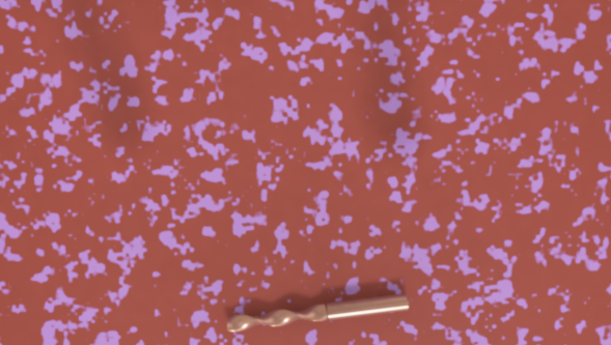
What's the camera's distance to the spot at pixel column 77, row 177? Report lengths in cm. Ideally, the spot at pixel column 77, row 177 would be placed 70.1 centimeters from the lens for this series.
21.2
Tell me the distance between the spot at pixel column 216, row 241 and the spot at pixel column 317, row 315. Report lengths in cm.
4.6
